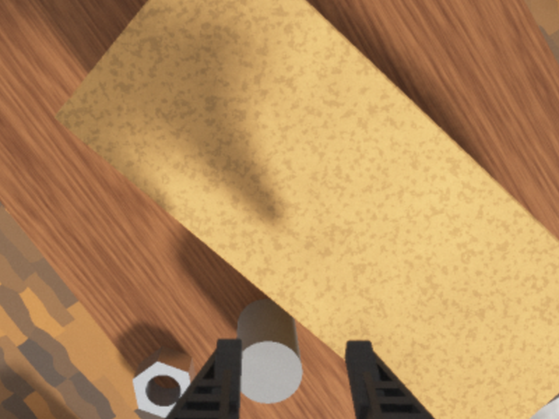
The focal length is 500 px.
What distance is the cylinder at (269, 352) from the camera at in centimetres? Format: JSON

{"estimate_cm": 20.1}

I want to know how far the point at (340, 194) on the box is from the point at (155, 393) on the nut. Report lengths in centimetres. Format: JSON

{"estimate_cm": 14.5}

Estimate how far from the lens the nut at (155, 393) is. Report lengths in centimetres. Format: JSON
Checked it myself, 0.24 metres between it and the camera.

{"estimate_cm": 24}

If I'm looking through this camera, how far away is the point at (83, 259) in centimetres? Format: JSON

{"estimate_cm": 22.8}

